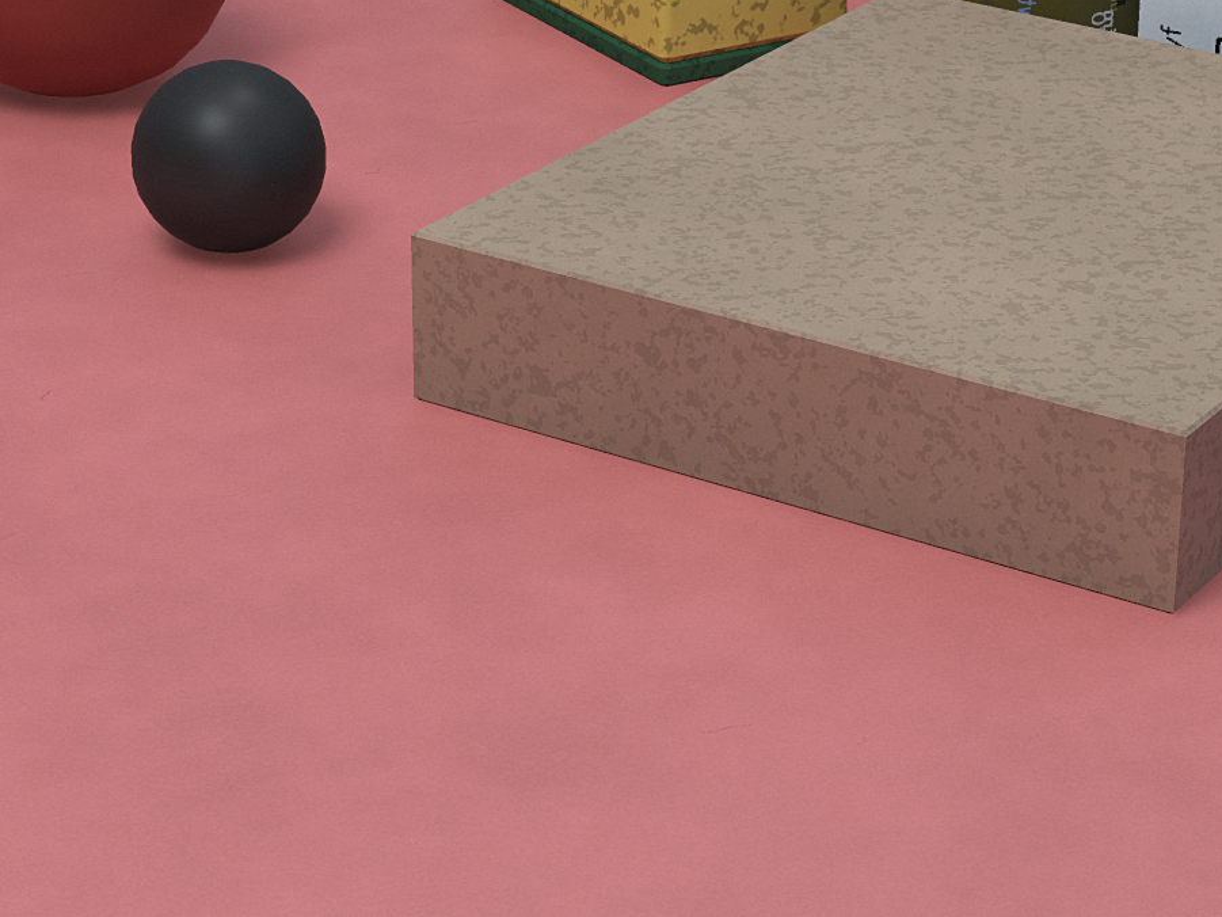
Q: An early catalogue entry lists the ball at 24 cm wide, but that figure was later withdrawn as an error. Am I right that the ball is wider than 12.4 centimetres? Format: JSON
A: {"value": false}
